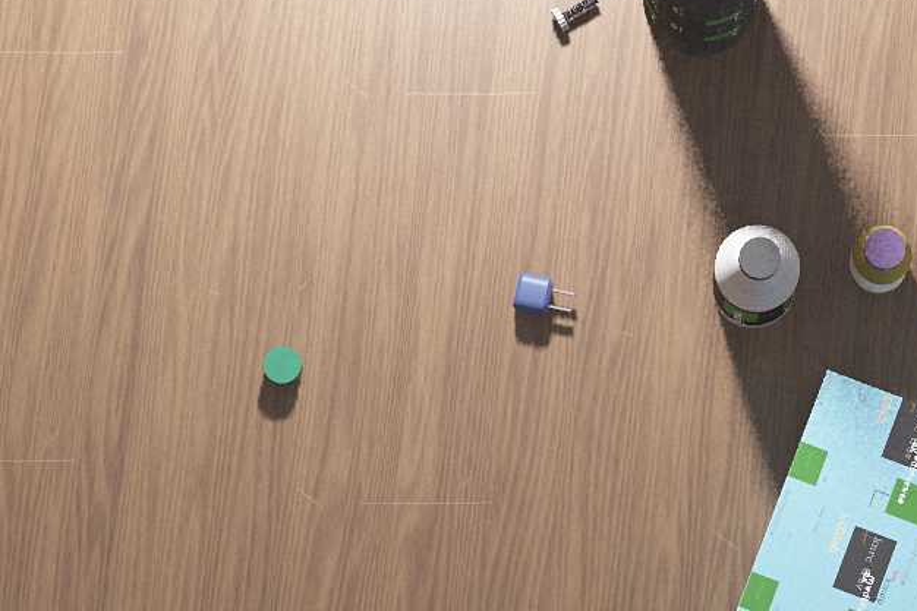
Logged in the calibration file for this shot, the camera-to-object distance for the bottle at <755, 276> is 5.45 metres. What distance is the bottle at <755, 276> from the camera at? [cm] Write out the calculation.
Depth: about 545.0 cm, as given
So the depth is 545.0 cm.
